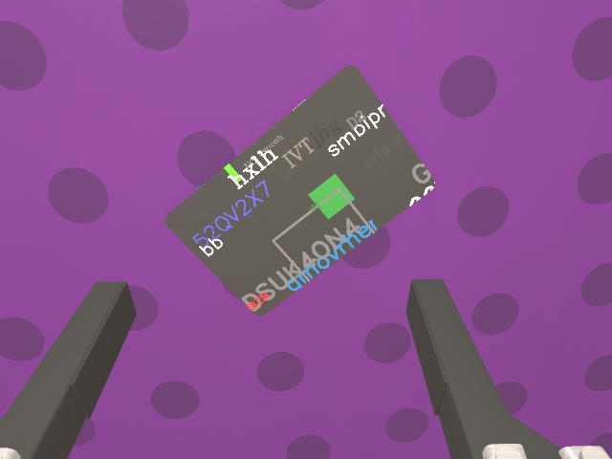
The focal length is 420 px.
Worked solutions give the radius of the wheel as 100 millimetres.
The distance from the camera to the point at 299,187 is 152 millimetres.
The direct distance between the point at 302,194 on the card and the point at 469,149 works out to 62 millimetres.
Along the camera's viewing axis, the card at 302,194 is 153 millimetres out.
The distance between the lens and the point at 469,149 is 153 millimetres.
